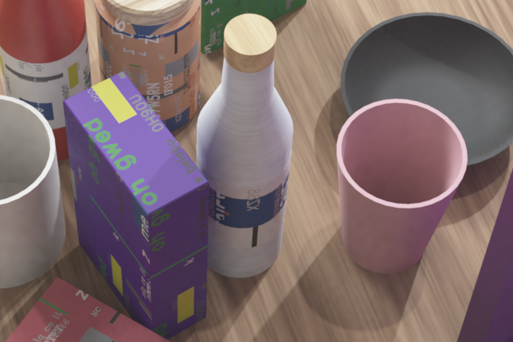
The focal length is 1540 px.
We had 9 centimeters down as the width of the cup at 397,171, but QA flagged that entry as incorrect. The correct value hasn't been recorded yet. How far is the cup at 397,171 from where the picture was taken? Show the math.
True size: about 7.9 cm
Endpoints: (339, 189), (460, 181)
Apparent size = sqrt((460 - 339)^2 + (189 - 181)^2) = 121 px
Depth = focal length * true size / apparent size = 1540 * 7.9 / 121 = 100.5 cm
